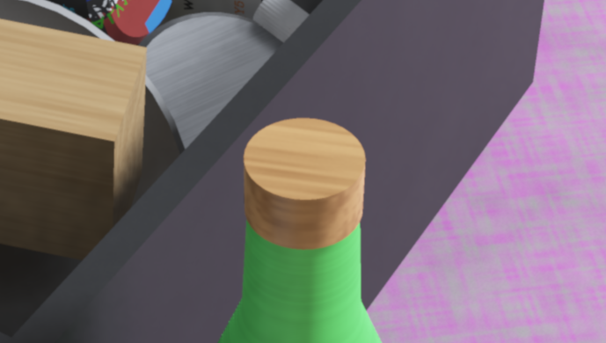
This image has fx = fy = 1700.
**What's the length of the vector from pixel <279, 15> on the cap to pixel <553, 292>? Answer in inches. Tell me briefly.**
I'd say 6.4 inches.

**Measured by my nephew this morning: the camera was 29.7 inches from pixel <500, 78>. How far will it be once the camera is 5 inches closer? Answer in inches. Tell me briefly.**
That would be 24.7 inches.

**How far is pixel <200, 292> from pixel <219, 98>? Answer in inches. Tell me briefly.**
6.8 inches

